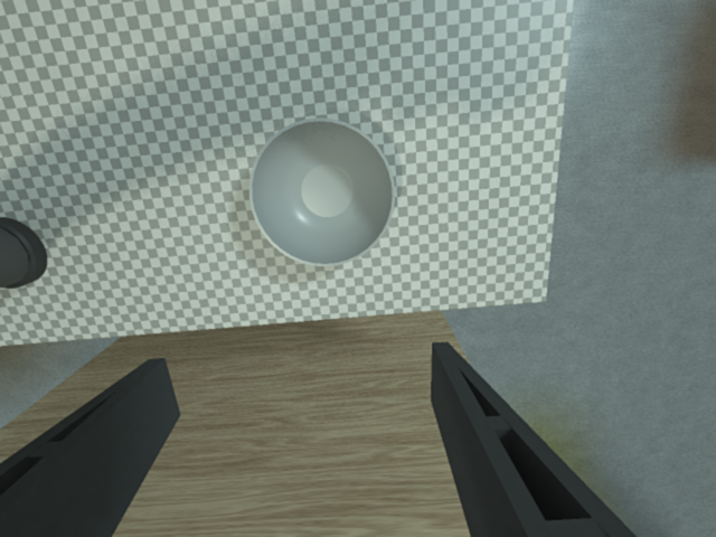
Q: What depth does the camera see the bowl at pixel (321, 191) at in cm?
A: Approximately 41.4 centimetres
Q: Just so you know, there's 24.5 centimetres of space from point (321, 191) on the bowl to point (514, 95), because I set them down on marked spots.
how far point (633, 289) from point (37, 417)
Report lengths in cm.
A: Approximately 185.8 centimetres
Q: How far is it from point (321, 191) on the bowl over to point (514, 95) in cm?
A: 24.5 centimetres
